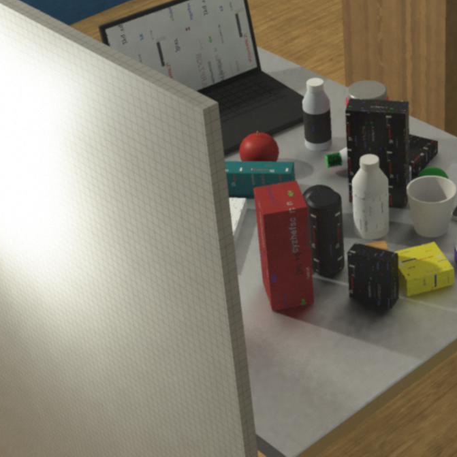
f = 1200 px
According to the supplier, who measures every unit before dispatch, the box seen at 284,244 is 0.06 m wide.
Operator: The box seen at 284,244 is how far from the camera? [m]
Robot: 1.45 m
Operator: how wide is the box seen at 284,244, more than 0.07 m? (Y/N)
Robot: N
